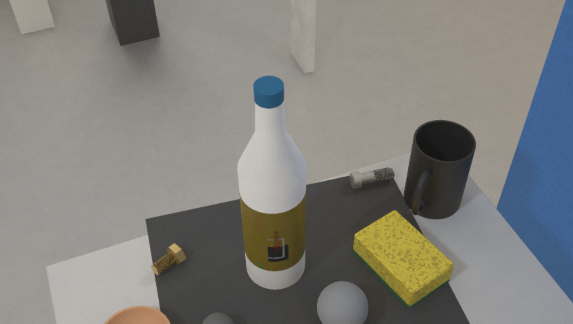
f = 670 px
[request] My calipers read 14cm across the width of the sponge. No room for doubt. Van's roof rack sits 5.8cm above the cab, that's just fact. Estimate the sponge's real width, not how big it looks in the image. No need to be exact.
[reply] The width of the sponge is 14cm.
